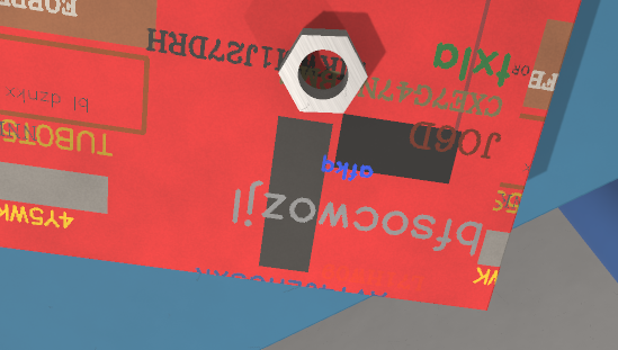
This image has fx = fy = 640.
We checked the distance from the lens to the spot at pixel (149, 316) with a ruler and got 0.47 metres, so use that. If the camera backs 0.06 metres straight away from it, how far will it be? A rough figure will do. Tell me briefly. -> It works out to 0.53 metres.
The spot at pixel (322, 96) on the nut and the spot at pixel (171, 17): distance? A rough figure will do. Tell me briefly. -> Straight line: 0.07 metres.
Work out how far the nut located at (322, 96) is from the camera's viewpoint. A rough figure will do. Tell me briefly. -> 0.28 metres.
